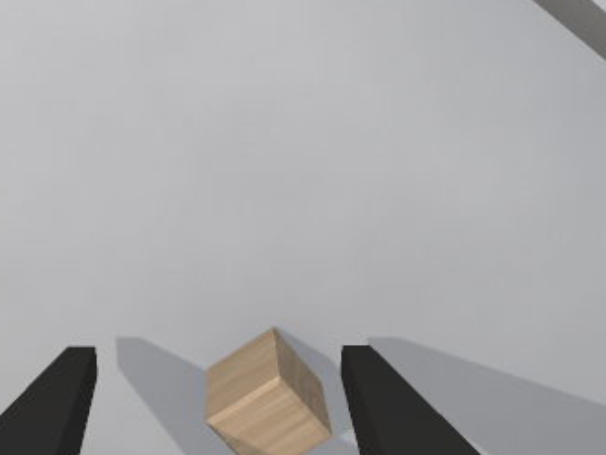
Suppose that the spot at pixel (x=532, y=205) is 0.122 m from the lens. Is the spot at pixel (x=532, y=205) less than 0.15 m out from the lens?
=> Yes.
